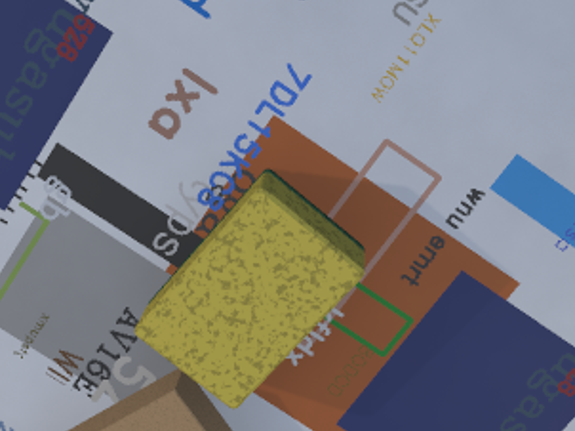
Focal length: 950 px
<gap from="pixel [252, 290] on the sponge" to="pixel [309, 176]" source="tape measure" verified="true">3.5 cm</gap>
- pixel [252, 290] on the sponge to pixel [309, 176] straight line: 3.5 cm
